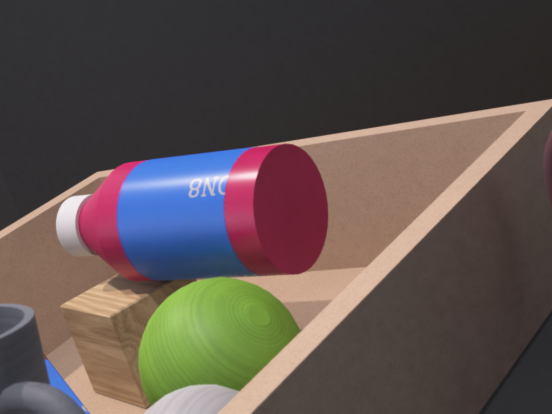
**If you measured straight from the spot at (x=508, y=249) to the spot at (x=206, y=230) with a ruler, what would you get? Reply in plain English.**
Going straight from the spot at (x=508, y=249) to the spot at (x=206, y=230) covers 12.6 centimeters.

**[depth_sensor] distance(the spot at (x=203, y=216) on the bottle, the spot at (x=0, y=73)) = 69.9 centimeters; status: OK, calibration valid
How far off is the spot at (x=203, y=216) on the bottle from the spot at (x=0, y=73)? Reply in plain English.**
Between the spot at (x=203, y=216) on the bottle and the spot at (x=0, y=73), the distance is 69.9 centimeters.

